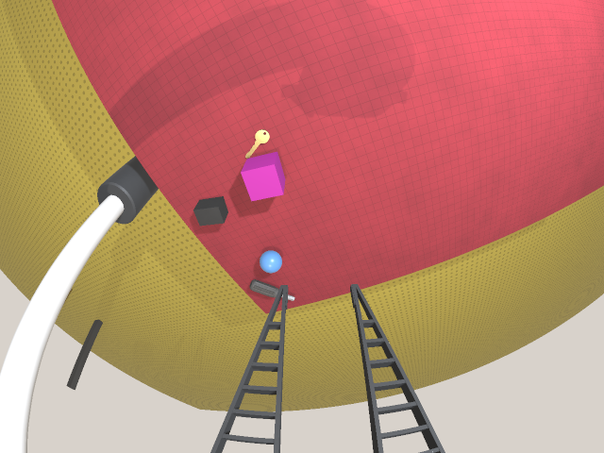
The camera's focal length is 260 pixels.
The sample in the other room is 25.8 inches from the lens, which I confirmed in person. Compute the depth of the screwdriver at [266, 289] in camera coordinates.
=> 19.5 inches
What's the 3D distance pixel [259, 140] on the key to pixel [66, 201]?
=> 66.4 inches
